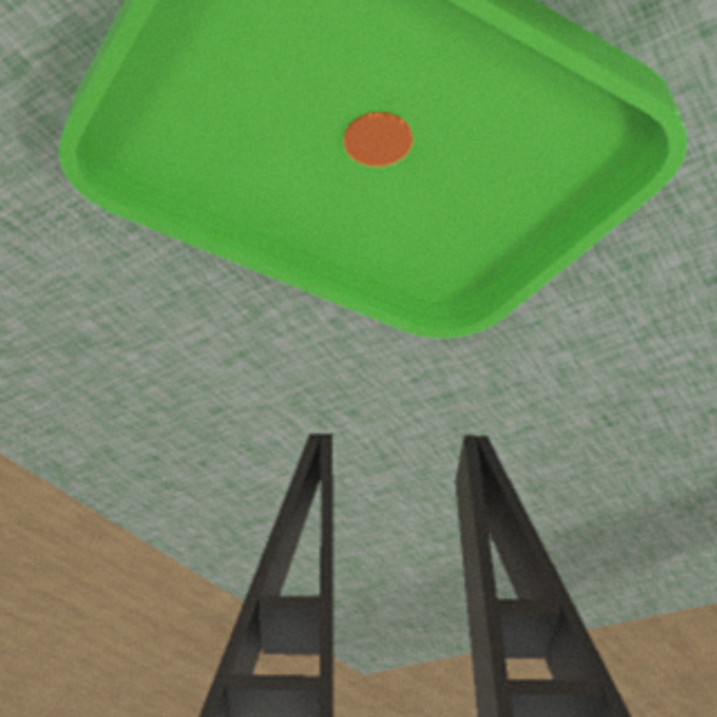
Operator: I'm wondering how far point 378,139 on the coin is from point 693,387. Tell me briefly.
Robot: Just about 21.7 cm.
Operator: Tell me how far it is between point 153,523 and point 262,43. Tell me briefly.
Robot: Roughly 34.4 cm in a straight line.
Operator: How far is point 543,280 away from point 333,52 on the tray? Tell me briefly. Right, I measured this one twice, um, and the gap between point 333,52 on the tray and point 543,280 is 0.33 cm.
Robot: That 0.33 cm doesn't fit this picture. I'd estimate 12.5 cm.
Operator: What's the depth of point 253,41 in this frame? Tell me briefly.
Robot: 30.1 cm from the camera.
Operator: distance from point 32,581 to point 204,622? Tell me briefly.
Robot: 45.7 cm
